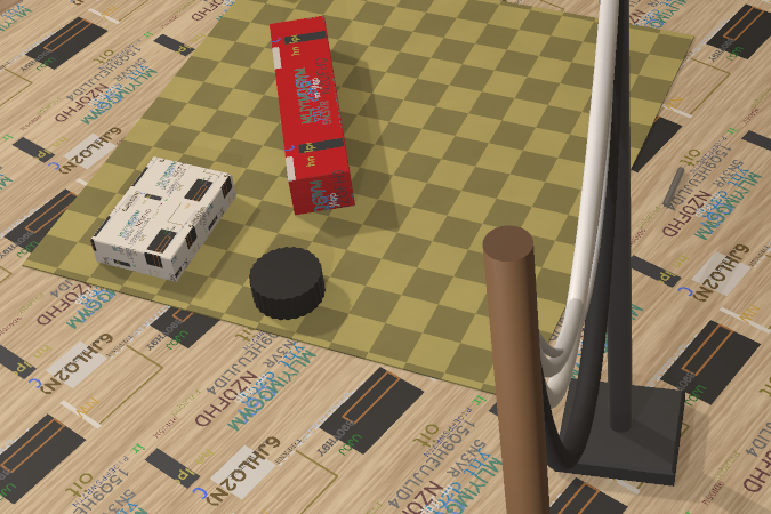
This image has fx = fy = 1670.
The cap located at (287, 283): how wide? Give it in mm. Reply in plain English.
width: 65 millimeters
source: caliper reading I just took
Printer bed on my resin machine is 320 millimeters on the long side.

Width-wise, the cap located at (287, 283) comes in at 65 millimeters.

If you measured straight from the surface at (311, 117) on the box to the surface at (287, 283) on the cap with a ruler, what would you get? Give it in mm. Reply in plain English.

Between the surface at (311, 117) on the box and the surface at (287, 283) on the cap, the distance is 210 millimeters.

